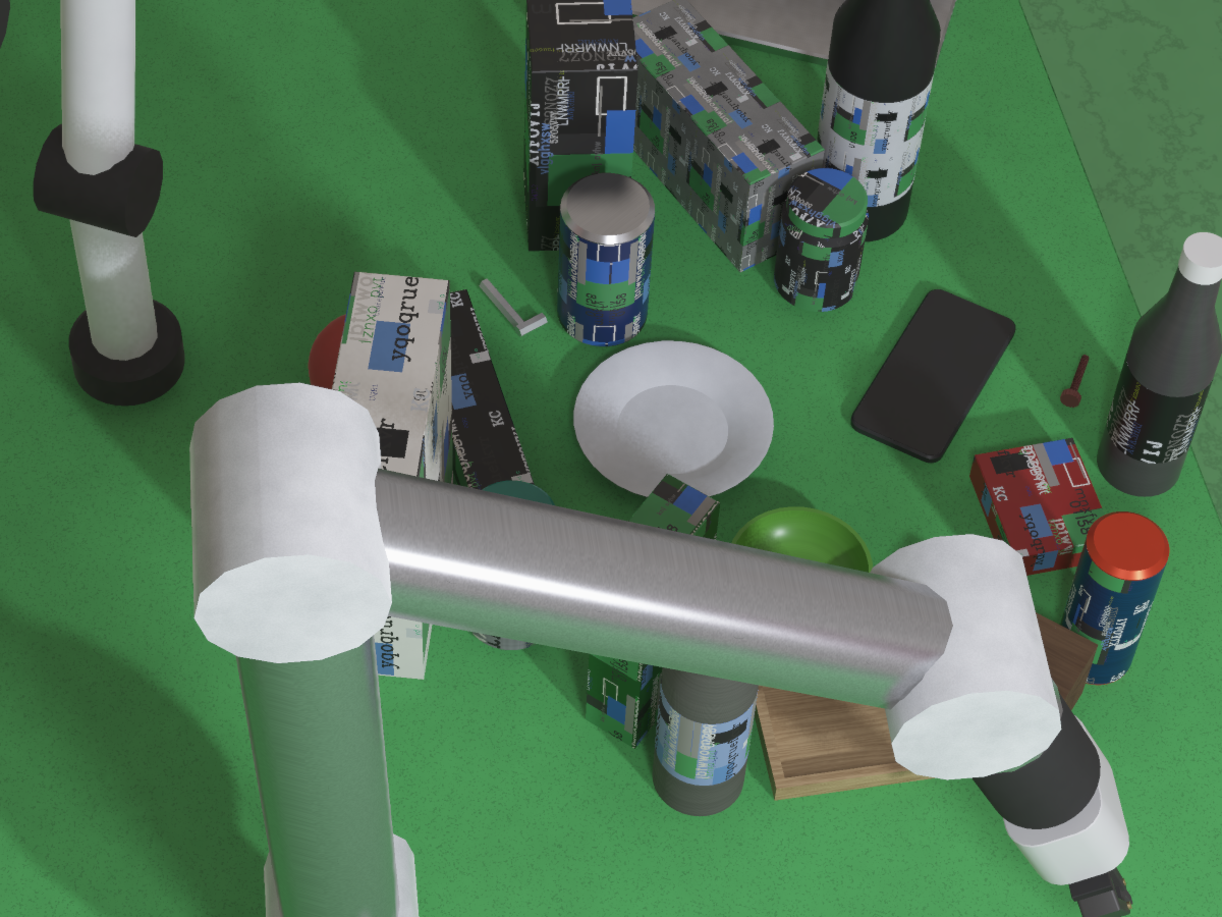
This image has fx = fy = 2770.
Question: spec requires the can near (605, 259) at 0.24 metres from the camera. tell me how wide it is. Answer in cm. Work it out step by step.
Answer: Distance from the camera ~ 194.7 cm
Edges: (559, 258), (651, 261)
Size in the image = sqrt((651 - 559)**2 + (261 - 258)**2) = 92 px
Actual size = distance from the camera * size in the image / focal length = 194.7 * 92 / 2770 = 6.5 cm
